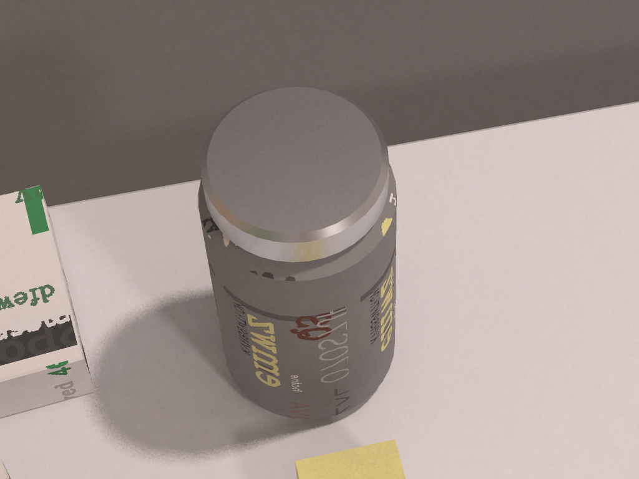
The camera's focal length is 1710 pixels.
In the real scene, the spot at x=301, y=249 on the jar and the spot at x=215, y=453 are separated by 12.3 centimeters, point to point.
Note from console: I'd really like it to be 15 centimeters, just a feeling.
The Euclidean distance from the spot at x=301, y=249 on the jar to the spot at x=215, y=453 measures 12.3 centimeters.
